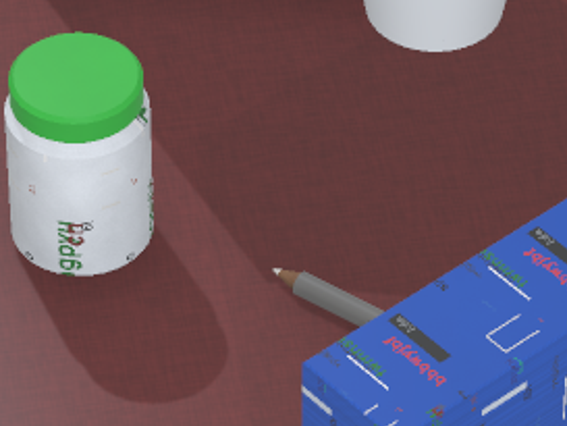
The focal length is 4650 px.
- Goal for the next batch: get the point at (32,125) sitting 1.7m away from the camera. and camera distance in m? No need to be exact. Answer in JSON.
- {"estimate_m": 2}
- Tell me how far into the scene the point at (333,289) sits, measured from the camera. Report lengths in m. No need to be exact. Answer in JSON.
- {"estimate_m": 2}
